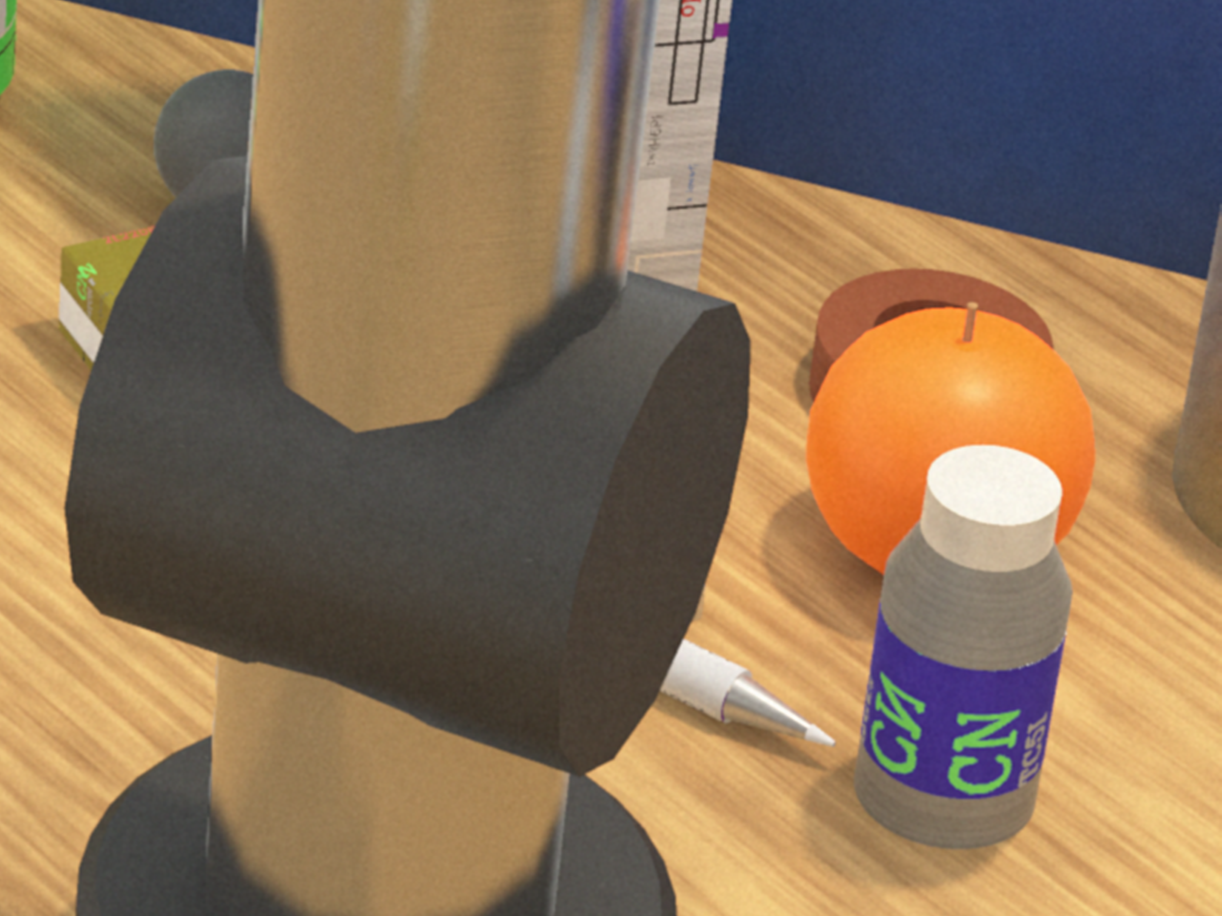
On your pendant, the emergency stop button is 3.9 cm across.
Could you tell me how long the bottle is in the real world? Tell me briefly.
9.5 cm end to end.
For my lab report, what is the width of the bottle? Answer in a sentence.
It measures about 4.2 cm.
